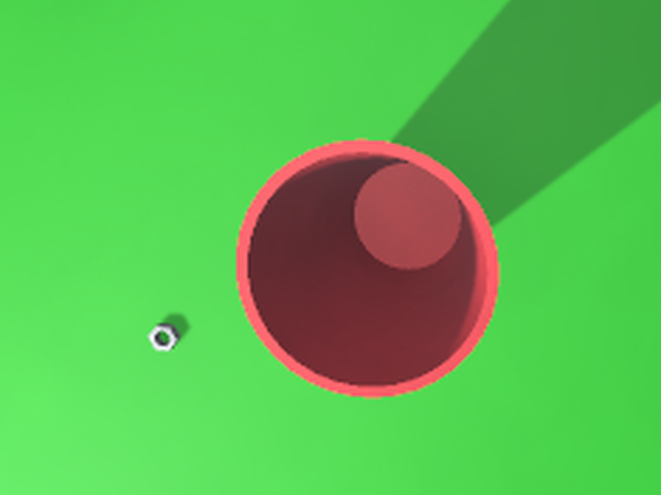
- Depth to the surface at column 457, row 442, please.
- 31.4 centimeters.
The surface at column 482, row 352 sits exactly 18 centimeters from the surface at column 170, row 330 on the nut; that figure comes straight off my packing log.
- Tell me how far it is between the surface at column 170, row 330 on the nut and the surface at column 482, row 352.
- 18 centimeters.
